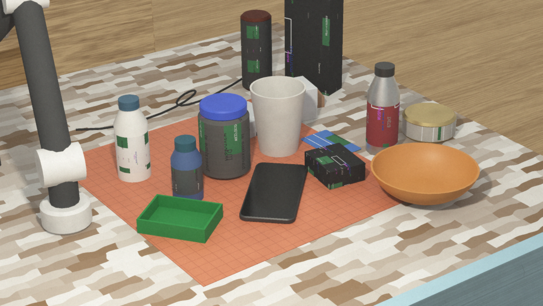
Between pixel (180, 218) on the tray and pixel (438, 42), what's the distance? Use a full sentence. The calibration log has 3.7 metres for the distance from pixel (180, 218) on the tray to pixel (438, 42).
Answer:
Measured point to point, pixel (180, 218) on the tray and pixel (438, 42) are 3.7 metres apart.
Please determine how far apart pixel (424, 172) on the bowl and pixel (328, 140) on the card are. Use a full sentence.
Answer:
A straight line from pixel (424, 172) on the bowl to pixel (328, 140) on the card would be 0.23 metres long.
